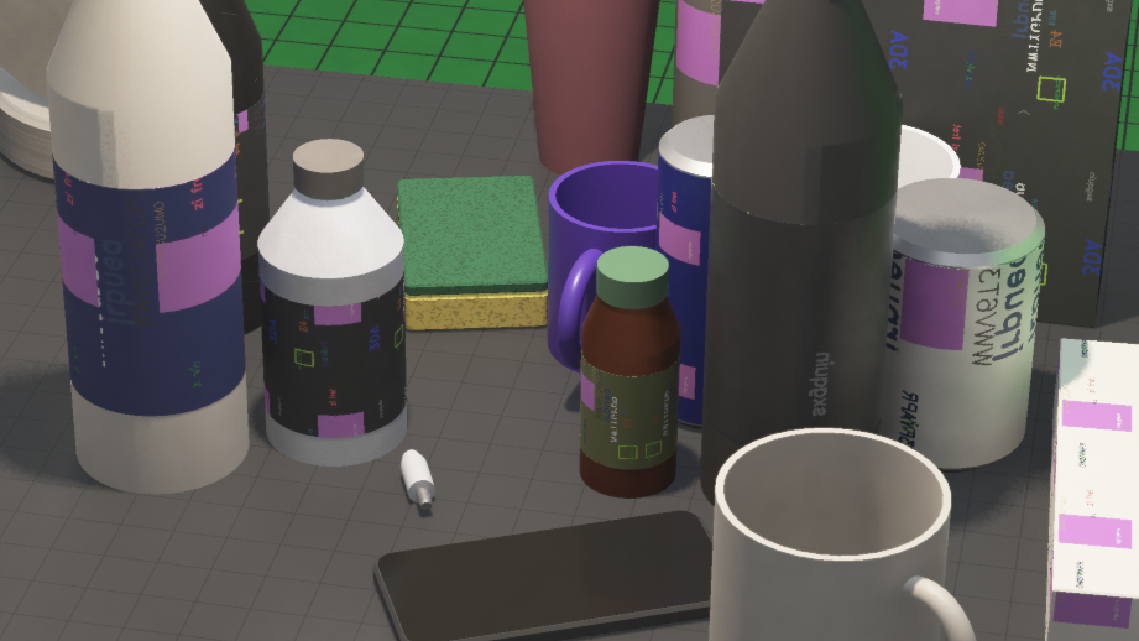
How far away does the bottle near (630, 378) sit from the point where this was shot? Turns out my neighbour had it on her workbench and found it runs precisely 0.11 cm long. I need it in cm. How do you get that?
0.11 cm can't be right, so I'll go by the picture.
Actual size ≈ 11.1 cm
Edge pixels: (627, 498), (633, 247)
Size in the image = √((633 − 627)² + (498 − 247)²) = 251 px
Focal length ≈ 3330 px
Distance from the camera = focal length × actual size / size in the image = 3330 × 11.1 / 251 = 147.3 cm
